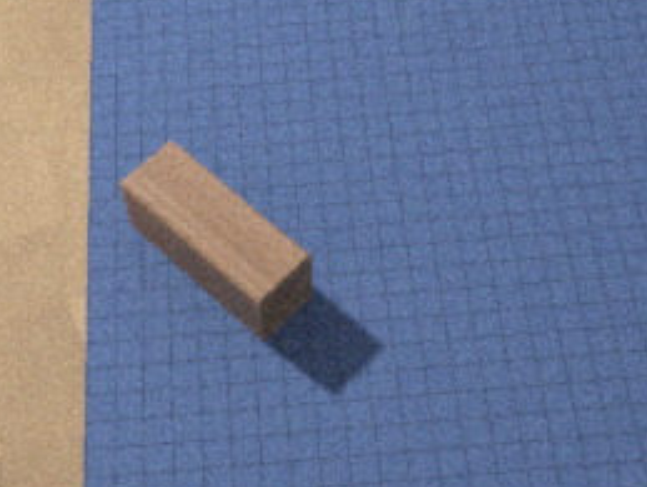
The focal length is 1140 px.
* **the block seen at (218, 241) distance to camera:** 33.7cm.
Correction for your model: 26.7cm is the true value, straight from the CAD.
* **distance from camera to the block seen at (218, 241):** 26.7cm.
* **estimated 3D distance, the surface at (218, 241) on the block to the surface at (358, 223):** 4.4cm.
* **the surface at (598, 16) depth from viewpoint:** 32.7cm.
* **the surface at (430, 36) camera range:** 32.4cm.
